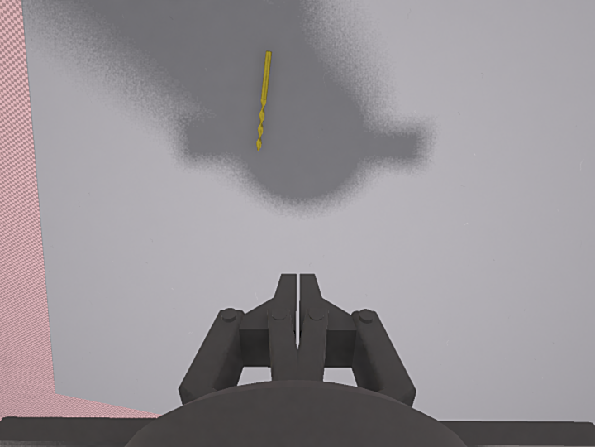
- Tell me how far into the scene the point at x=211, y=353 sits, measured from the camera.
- The distance from the camera to the point at x=211, y=353 is 95 mm.
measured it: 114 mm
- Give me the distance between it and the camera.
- The z-distance from the camera to the point at x=211, y=353 is 114 mm.
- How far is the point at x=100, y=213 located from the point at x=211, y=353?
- The straight-line distance between the point at x=100, y=213 and the point at x=211, y=353 is 276 mm.
